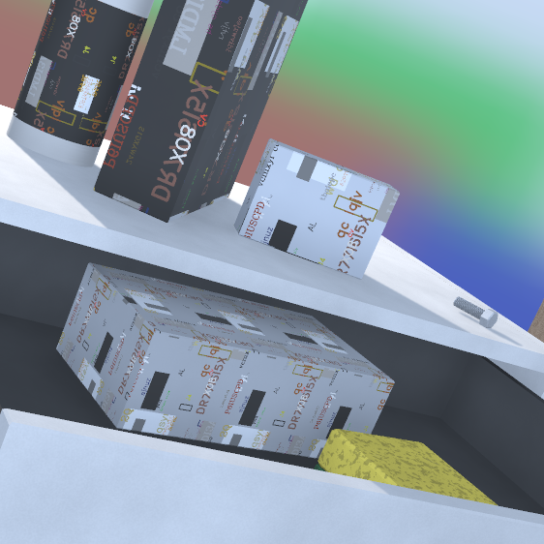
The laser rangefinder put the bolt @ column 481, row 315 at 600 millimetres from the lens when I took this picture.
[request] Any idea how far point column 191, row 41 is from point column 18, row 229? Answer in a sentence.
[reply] As the crow flies, point column 191, row 41 to point column 18, row 229 is 117 millimetres.
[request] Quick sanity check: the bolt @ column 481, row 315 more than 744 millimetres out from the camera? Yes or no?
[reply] No
